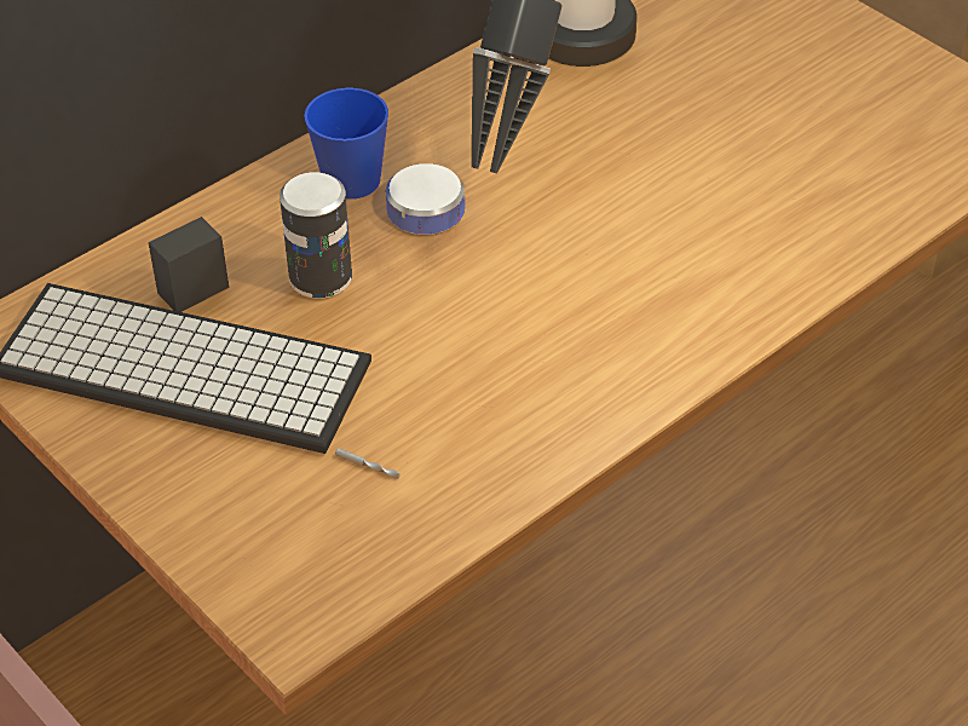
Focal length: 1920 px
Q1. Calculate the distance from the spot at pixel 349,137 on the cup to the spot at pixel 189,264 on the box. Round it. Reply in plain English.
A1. approx 1 ft

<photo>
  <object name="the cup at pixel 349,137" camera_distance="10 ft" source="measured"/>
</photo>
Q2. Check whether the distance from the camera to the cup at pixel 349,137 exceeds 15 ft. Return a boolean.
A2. false

